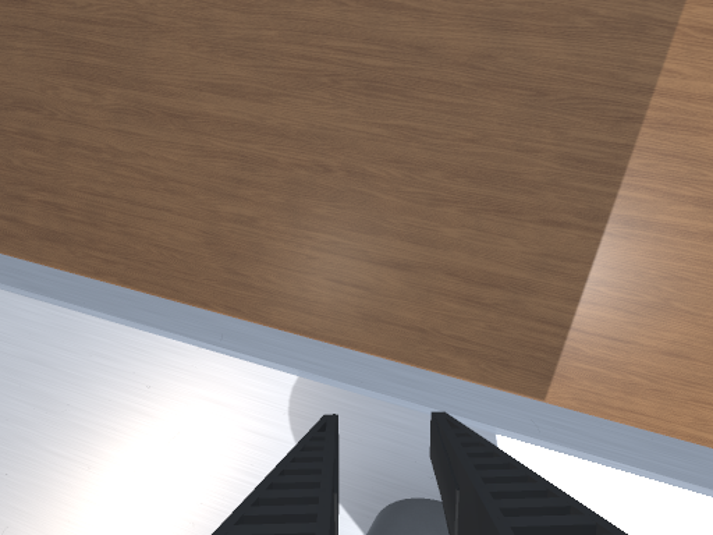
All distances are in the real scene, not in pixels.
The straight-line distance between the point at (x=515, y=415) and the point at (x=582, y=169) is 668 mm.
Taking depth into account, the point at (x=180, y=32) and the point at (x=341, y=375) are 861 mm apart.
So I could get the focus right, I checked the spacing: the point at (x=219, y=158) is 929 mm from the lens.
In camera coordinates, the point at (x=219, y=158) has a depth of 929 mm.
